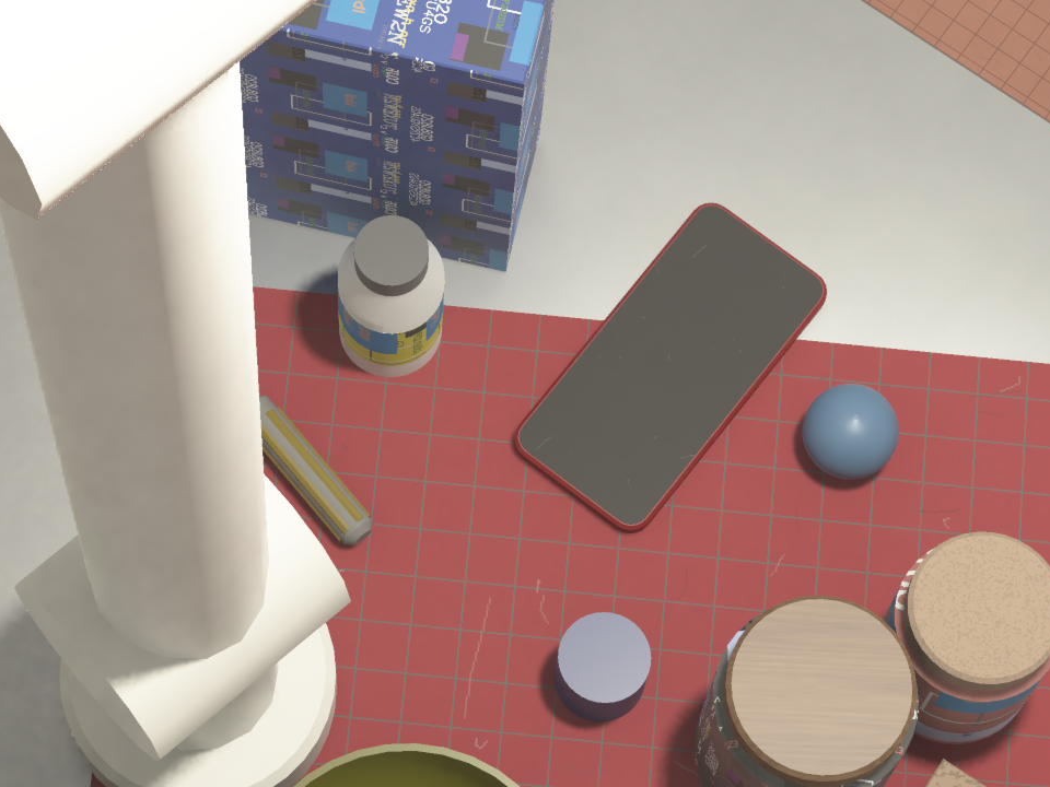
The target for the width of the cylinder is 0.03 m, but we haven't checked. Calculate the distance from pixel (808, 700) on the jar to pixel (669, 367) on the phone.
0.2 m.
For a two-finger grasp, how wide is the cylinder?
0.04 m.
